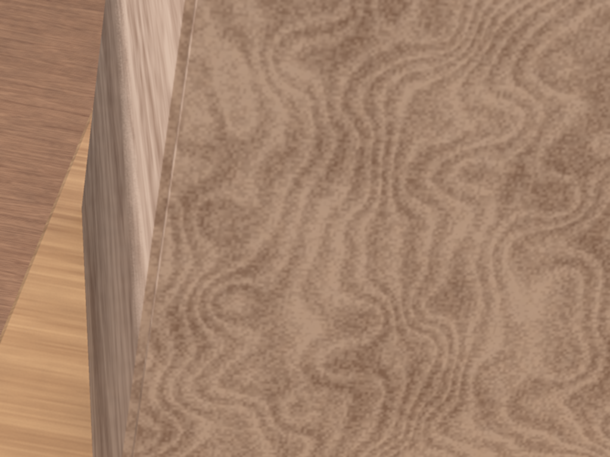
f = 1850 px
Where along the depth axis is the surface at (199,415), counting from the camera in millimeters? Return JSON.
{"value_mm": 703}
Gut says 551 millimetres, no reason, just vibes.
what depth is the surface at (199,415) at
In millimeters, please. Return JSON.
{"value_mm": 703}
